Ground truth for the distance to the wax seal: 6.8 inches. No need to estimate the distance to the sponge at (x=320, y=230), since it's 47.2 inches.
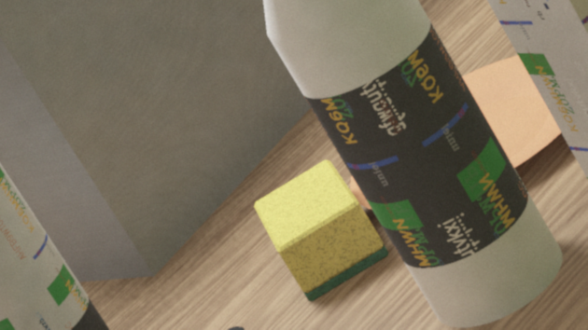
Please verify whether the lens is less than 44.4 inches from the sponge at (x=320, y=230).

No.

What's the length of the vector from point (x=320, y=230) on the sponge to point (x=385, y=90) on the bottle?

Approximately 7.9 inches.

